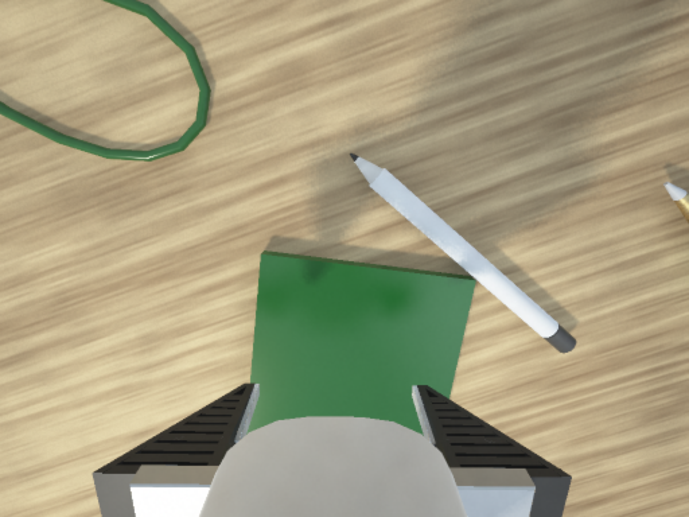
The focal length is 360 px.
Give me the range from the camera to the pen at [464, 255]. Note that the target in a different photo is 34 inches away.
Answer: 6 inches.
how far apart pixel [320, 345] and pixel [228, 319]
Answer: 2 inches.
